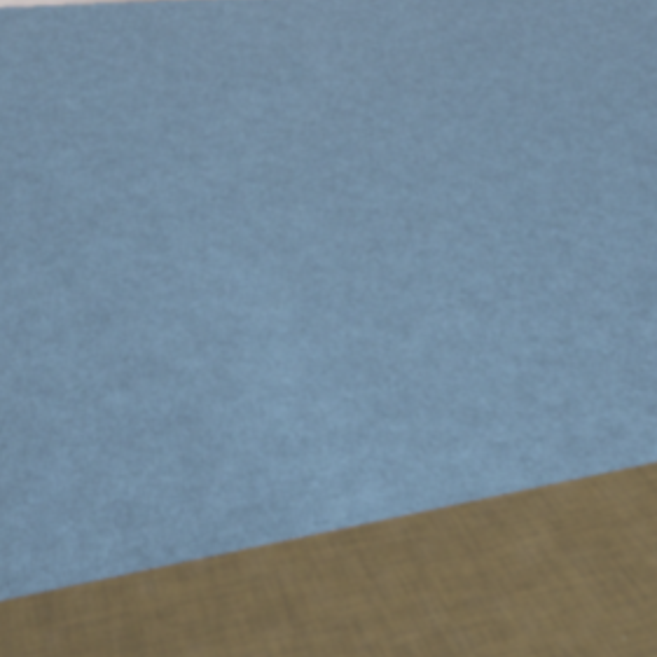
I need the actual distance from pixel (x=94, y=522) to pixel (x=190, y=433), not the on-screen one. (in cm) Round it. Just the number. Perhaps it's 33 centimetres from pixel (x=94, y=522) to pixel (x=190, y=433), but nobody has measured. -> 29
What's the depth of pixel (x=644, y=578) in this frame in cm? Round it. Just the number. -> 27
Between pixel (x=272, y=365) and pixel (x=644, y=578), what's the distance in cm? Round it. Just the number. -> 169
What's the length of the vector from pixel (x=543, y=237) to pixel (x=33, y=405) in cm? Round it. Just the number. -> 145
